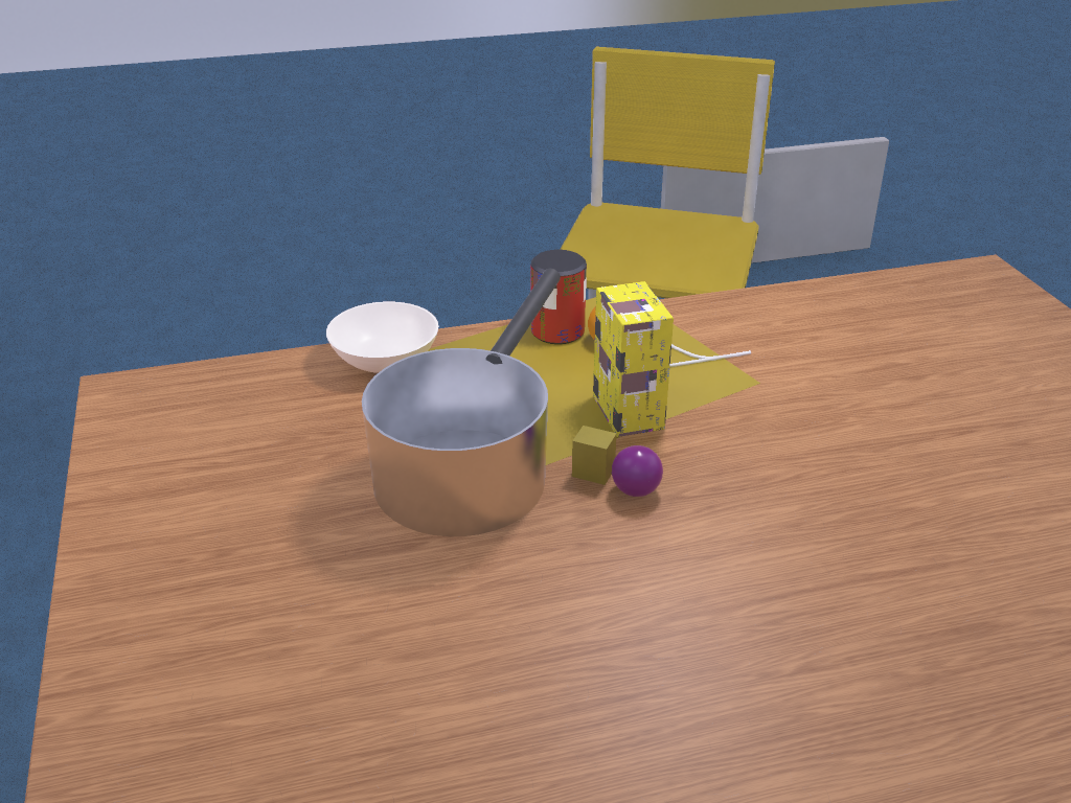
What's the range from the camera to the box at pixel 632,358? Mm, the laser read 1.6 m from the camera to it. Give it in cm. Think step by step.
Depth = 160.0 cm (your figure)
Answer: 160.0 cm
